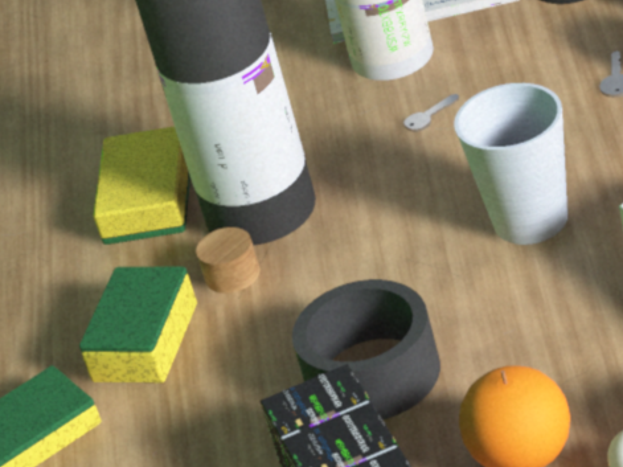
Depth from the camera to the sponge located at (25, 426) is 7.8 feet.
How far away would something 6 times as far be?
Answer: 46.8 feet
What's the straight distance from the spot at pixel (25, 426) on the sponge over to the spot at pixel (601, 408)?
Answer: 1.7 feet
